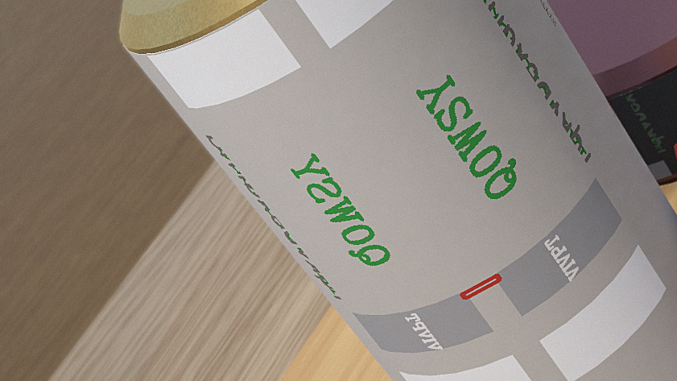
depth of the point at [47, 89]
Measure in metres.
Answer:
The z-distance from the camera to the point at [47, 89] is 3.289 metres.
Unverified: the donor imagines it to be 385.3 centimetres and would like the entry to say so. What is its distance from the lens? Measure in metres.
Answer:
The z-distance from the camera to the point at [47, 89] is 3.289 metres.
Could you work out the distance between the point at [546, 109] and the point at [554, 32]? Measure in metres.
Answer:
Going straight from the point at [546, 109] to the point at [554, 32] covers 0.016 metres.
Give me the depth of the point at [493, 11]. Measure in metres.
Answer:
The point at [493, 11] is at a depth of 0.212 metres.
